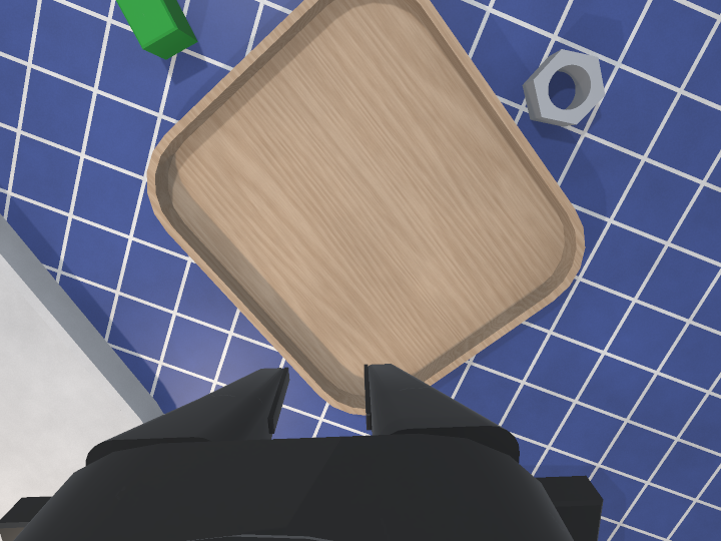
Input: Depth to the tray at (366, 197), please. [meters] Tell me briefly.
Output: Approximately 0.246 metres.
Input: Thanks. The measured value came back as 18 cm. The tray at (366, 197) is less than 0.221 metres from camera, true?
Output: yep
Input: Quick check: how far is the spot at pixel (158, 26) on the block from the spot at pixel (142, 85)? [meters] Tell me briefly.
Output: It comes to 0.031 metres.
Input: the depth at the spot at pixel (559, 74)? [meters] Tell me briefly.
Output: The depth is 0.168 metres.
